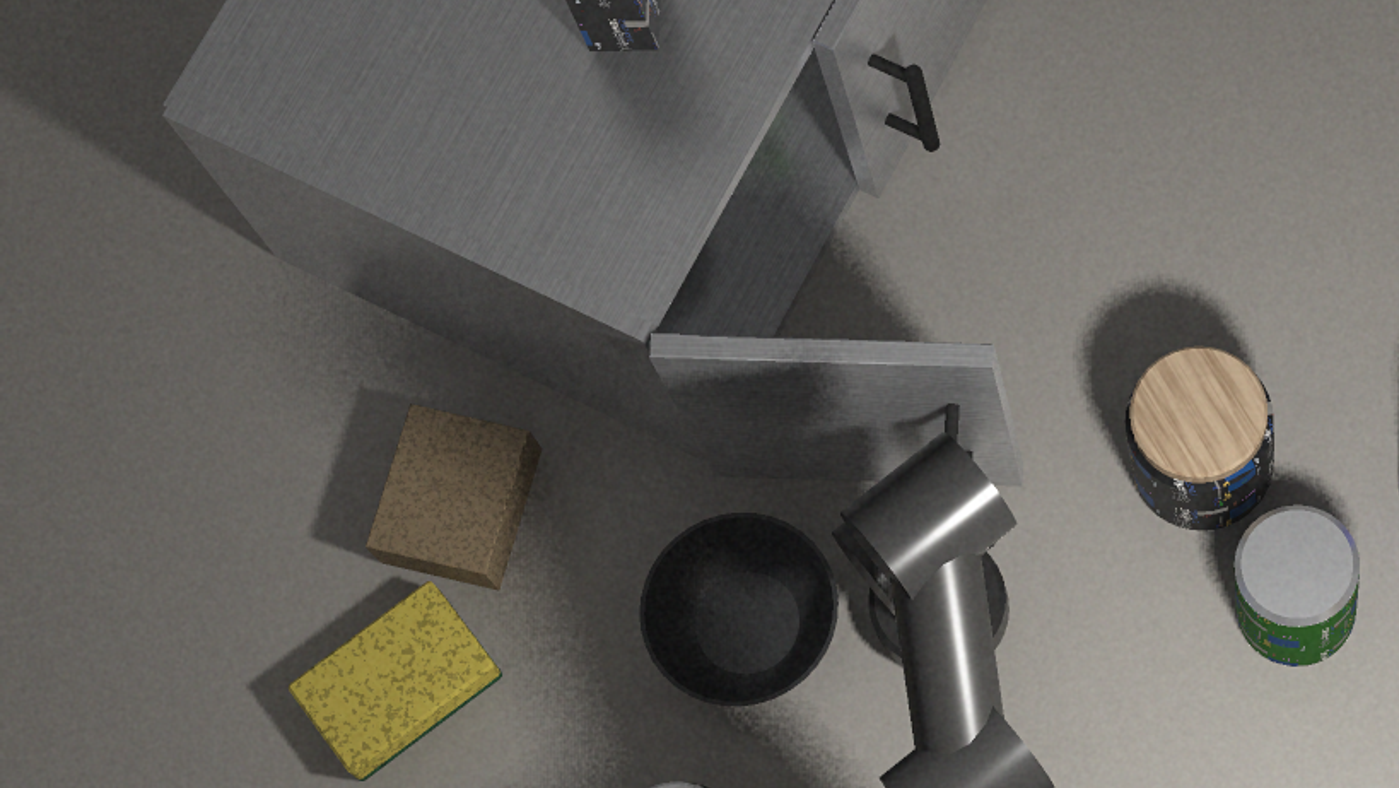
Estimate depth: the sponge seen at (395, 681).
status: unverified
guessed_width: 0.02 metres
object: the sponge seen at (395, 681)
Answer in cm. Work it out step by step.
True span ≈ 7.7 cm
Edges: (358, 632), (431, 731)
Span in the image = sqrt((431 - 358)^2 + (731 - 632)^2) = 123 px
Focal length ≈ 3480 px
Distance = focal length * true span / span in the image = 3480 * 7.7 / 123 = 217.9 cm
